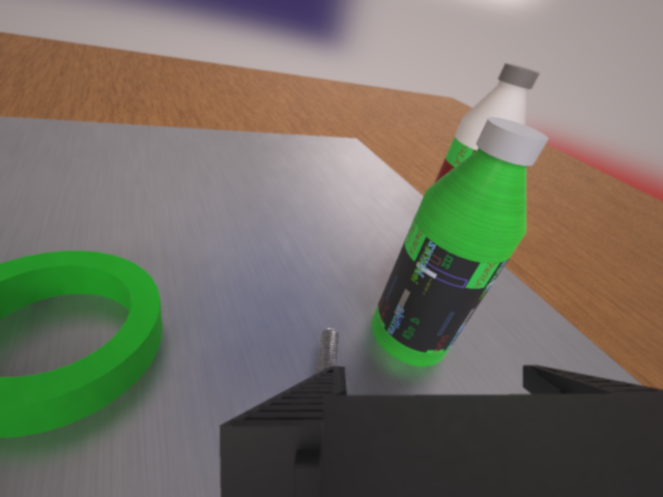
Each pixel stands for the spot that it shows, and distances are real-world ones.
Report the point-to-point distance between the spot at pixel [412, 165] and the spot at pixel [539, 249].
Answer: 1118 millimeters.
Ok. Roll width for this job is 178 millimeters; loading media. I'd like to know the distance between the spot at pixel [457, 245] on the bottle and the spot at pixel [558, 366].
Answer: 166 millimeters.
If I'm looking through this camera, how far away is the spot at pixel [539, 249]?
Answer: 2087 millimeters.
